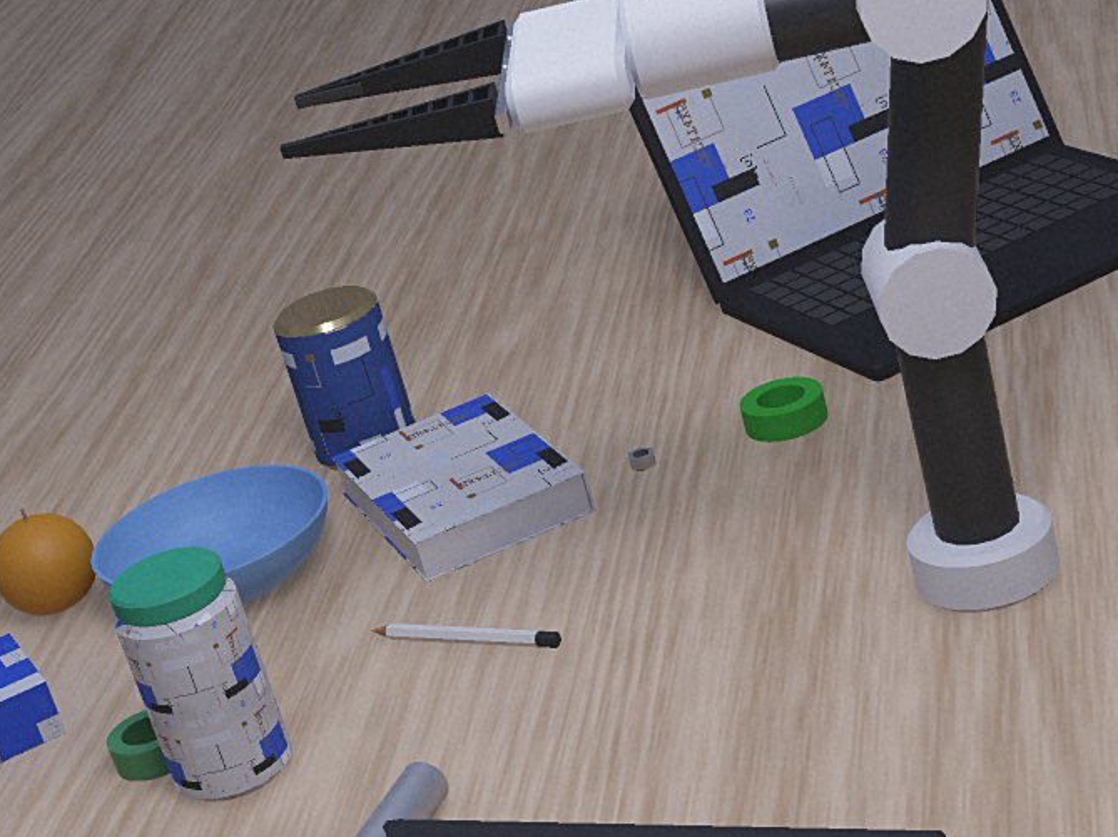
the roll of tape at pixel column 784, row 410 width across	0.05 m
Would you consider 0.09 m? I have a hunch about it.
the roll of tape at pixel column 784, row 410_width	0.05 m
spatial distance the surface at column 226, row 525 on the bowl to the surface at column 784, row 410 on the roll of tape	0.38 m
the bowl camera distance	1.77 m
